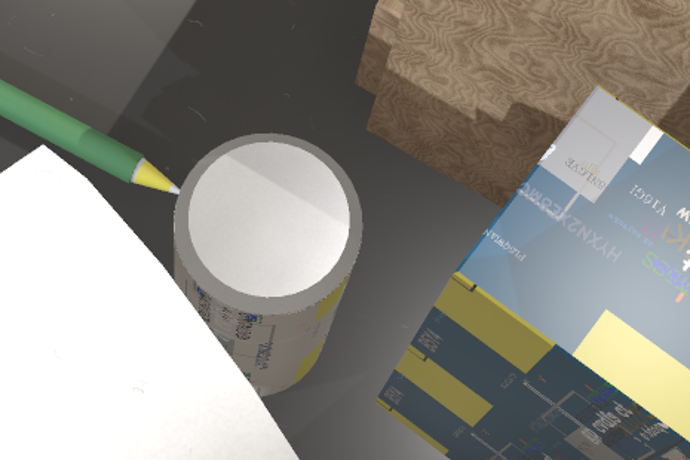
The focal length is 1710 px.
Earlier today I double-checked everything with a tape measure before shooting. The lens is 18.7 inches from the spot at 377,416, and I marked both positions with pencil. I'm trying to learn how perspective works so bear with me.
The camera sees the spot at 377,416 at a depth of 18.7 inches.
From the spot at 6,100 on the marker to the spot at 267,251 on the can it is 5.5 inches.
